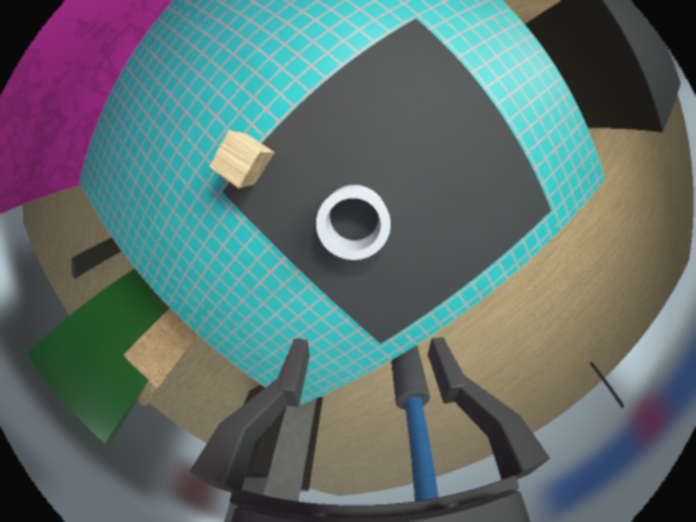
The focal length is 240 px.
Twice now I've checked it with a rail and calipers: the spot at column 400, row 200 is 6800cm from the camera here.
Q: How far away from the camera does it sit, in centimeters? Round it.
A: 6800cm can't be right. It looks like about 35cm.
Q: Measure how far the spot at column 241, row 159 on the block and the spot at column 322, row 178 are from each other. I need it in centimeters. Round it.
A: 12cm.
